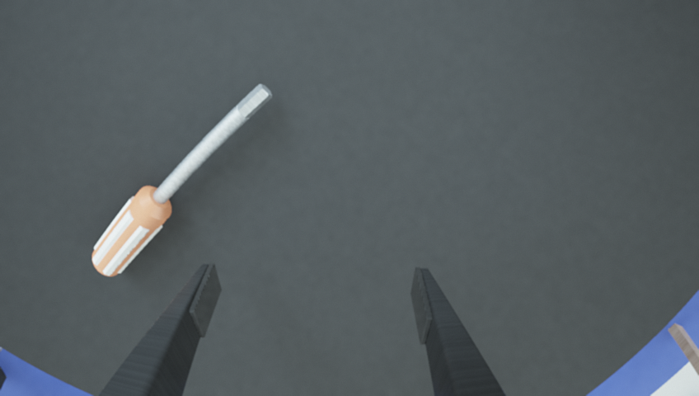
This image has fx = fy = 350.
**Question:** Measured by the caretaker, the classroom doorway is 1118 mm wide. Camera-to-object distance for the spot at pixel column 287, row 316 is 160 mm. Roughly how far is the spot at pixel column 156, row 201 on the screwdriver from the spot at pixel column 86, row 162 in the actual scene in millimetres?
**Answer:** 39

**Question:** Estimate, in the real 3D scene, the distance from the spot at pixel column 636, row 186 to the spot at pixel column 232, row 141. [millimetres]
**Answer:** 186

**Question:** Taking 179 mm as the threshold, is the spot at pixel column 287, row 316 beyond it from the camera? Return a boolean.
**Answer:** false

